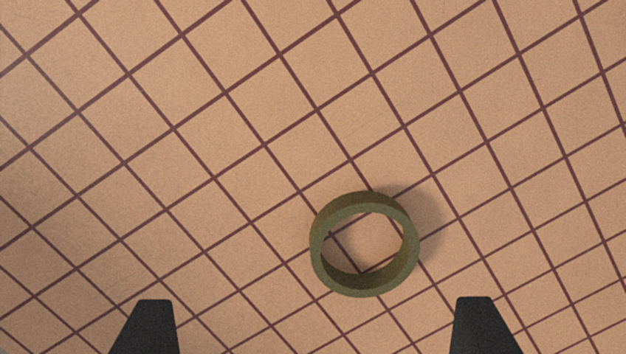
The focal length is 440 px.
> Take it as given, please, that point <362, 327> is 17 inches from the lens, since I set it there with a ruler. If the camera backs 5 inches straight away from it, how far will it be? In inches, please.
22 inches.
